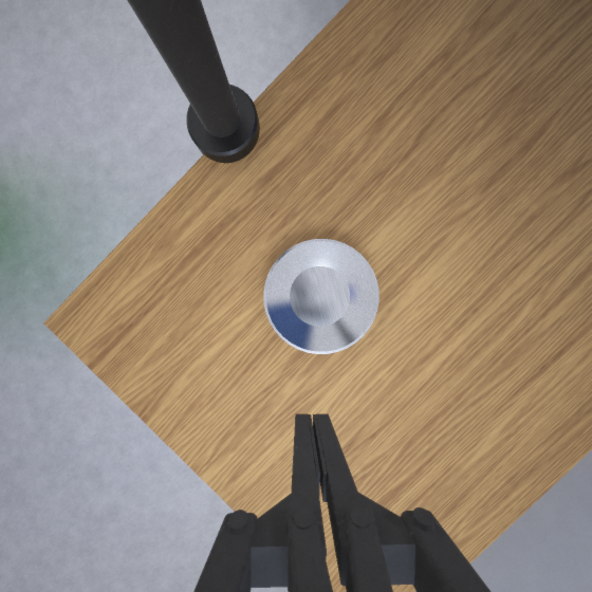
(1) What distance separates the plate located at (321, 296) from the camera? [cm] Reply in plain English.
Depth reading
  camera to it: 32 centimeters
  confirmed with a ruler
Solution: It's 32 centimeters away.
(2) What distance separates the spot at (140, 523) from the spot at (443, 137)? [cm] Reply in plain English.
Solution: 155 centimeters
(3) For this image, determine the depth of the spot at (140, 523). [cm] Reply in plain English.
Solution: 98 centimeters from the camera.
